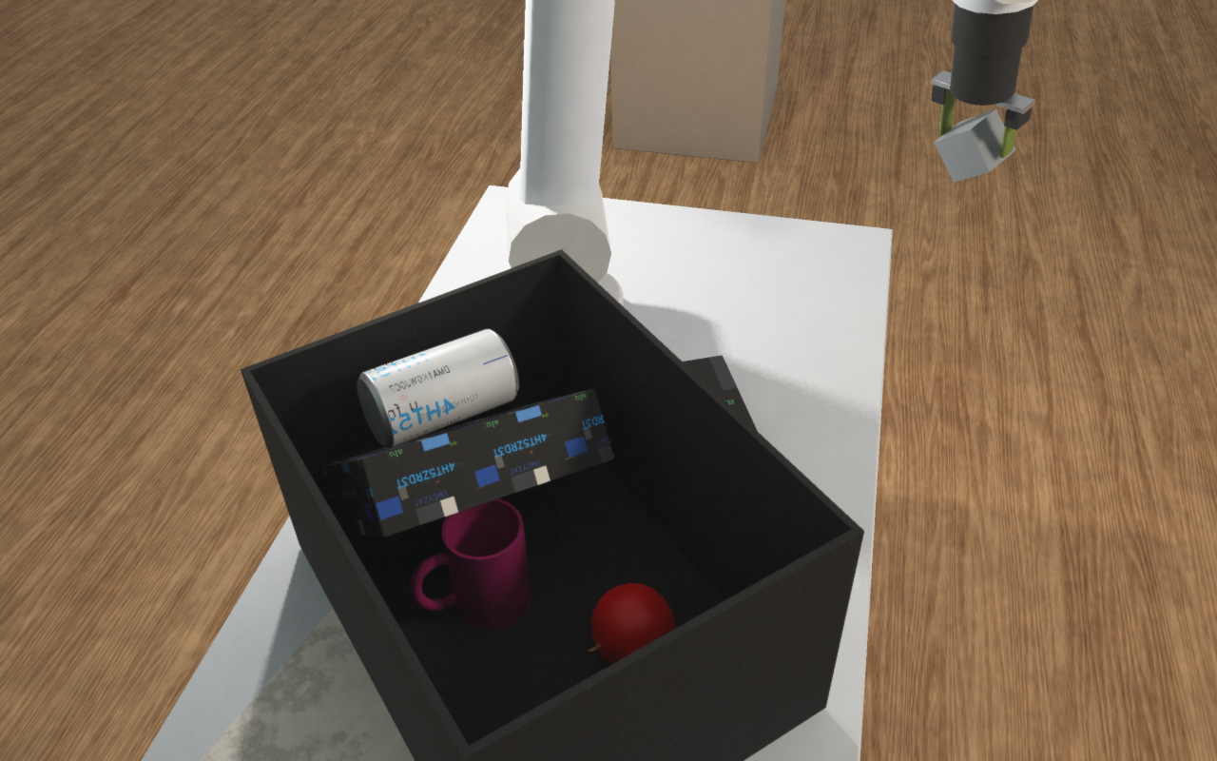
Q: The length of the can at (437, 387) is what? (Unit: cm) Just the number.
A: 13
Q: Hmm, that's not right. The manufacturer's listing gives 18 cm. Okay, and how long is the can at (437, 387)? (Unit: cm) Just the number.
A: 18
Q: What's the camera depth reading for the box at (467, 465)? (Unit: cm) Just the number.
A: 114.5
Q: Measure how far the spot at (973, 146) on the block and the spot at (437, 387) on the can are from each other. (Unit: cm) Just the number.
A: 87.8
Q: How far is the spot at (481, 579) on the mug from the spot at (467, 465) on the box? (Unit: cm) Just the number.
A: 14.1
